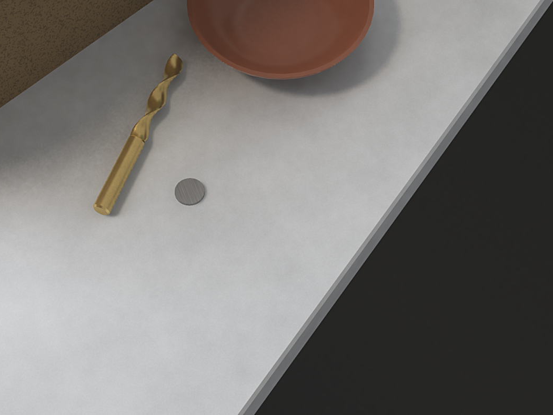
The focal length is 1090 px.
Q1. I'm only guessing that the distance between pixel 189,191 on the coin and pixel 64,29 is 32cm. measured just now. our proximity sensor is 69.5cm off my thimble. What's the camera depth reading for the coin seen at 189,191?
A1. roughly 66.6cm

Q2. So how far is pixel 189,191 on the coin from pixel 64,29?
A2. roughly 13.2cm

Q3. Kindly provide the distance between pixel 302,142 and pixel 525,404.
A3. roughly 95.4cm

